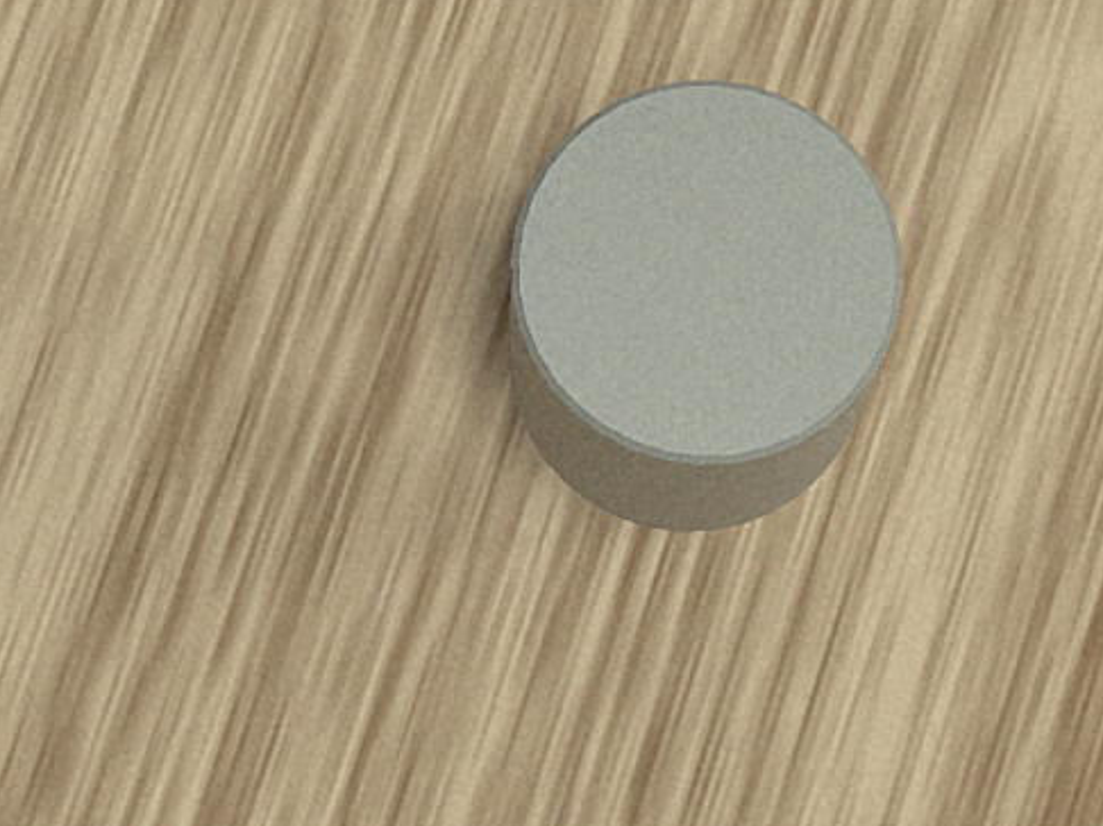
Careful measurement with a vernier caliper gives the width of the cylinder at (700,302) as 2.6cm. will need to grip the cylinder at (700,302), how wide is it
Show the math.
Actual size = 2.6 cm (from the question)
Answer: 2.6 cm
